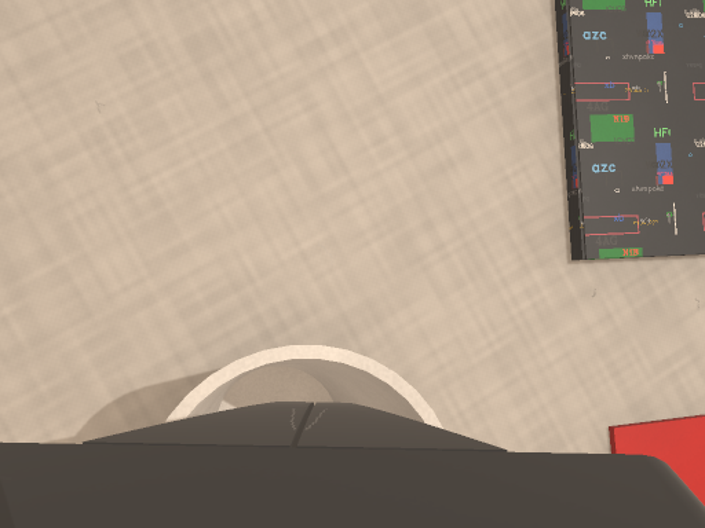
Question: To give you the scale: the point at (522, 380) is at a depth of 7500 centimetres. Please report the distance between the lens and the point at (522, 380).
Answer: It looks closer to 26.7 centimetres, so I'd double-check that 7500 centimetres.

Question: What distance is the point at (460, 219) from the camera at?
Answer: 26.6 centimetres

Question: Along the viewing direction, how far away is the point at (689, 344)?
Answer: 27.9 centimetres

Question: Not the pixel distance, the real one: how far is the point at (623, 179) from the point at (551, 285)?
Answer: 4.8 centimetres

